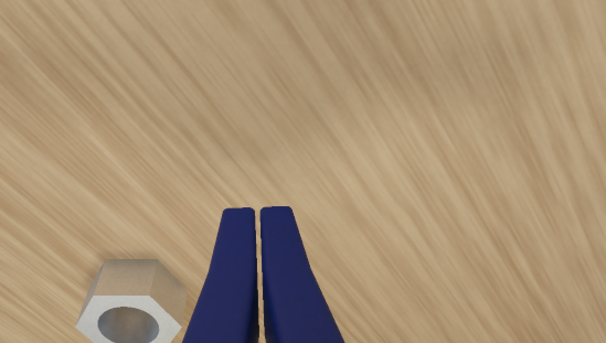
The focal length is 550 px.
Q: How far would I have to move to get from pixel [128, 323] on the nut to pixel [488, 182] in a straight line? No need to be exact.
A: 0.11 m.
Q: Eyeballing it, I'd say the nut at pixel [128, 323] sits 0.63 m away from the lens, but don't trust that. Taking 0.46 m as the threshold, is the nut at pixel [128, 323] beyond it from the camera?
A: No.
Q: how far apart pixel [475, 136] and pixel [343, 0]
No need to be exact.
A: 0.05 m.
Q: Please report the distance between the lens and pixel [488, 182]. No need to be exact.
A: 0.14 m.
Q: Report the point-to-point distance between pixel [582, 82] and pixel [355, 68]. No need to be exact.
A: 0.05 m.
